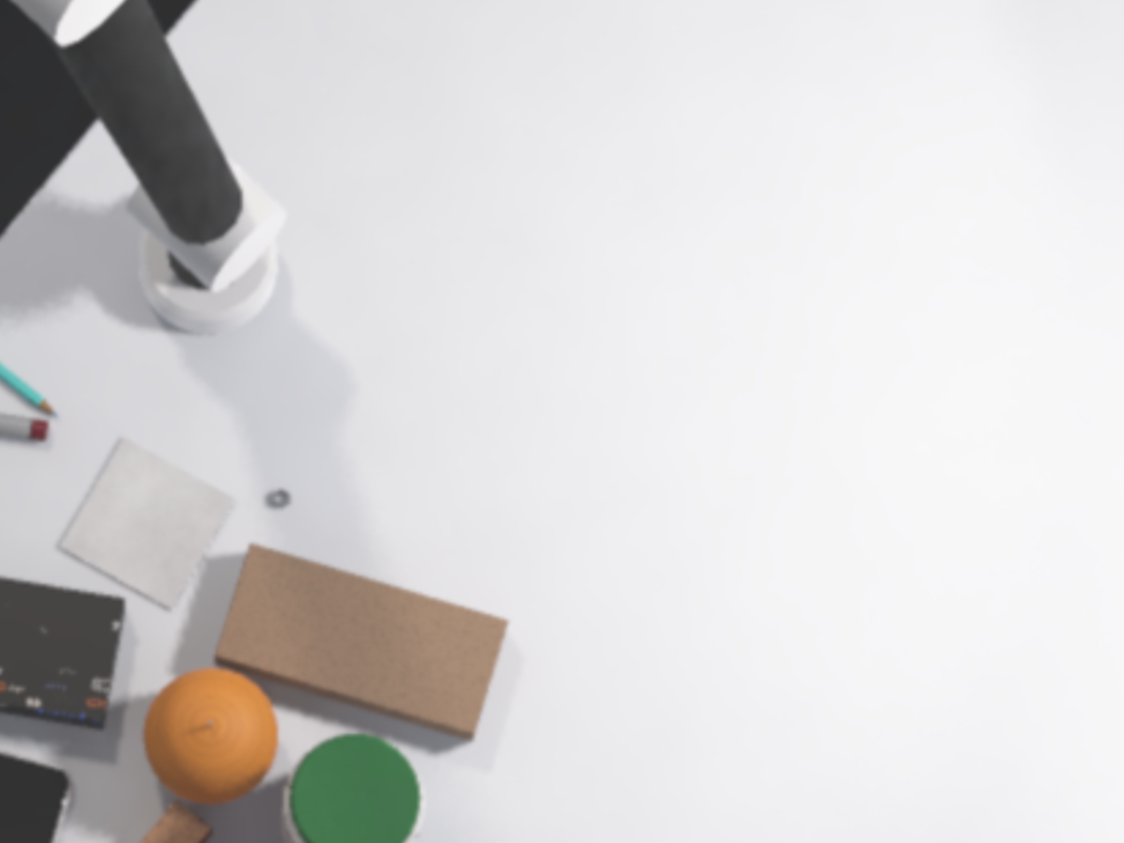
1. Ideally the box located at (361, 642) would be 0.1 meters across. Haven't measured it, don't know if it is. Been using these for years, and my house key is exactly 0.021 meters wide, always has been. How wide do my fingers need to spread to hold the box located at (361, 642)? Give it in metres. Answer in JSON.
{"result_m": 0.07}
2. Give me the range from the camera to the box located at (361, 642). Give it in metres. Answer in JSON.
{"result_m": 2.28}
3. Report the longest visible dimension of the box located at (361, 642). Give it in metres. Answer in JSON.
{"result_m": 0.15}
